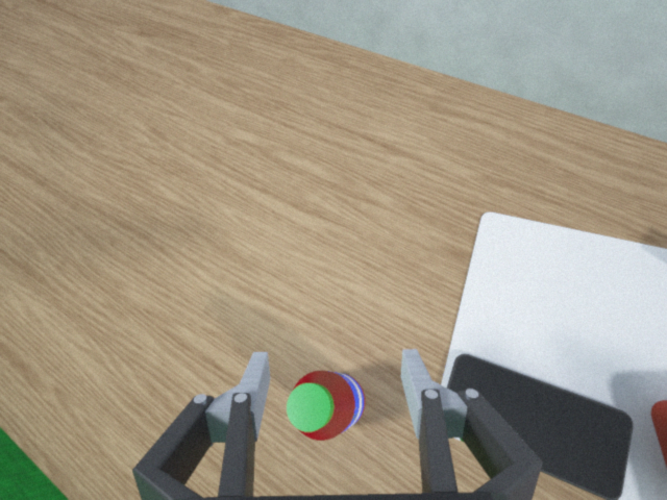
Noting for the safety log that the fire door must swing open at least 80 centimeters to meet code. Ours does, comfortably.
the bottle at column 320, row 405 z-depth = 25.1 centimeters.
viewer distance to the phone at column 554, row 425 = 32.3 centimeters.
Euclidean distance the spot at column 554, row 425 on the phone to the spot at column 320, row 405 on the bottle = 21.5 centimeters.
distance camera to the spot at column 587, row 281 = 36.4 centimeters.
